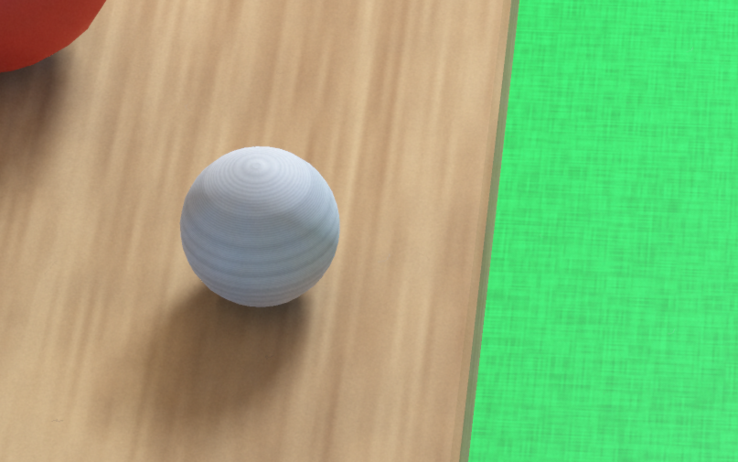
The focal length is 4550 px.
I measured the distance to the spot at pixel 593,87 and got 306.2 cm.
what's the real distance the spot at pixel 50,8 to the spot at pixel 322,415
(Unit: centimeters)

19.6 cm

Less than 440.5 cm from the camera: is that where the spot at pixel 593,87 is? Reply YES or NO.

YES

